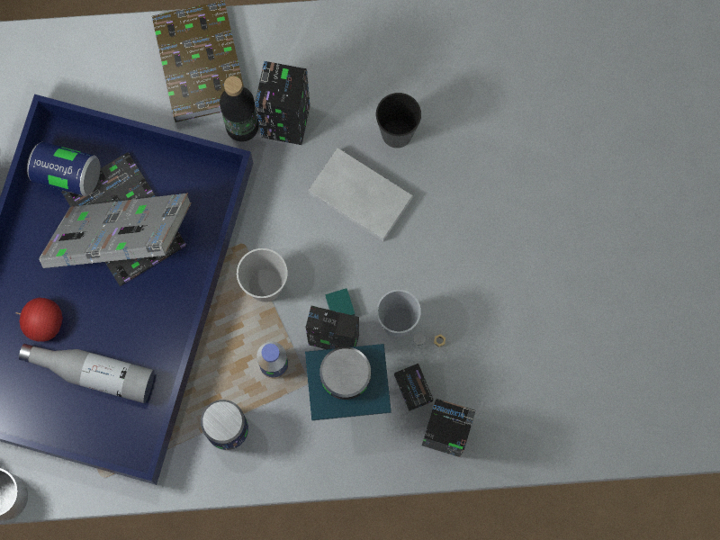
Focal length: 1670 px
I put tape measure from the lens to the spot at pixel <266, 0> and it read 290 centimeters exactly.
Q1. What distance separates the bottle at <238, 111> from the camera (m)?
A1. 2.08

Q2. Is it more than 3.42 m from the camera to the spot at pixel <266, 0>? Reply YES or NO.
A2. NO

